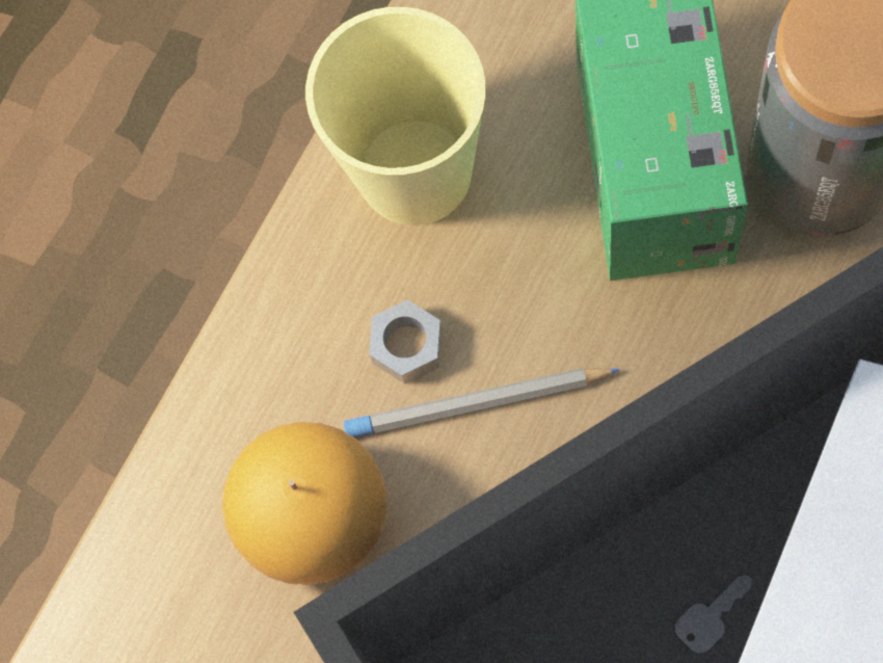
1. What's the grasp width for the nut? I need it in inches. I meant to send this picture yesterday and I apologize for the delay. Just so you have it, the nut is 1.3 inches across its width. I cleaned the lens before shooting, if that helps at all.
It's 1.3 inches.
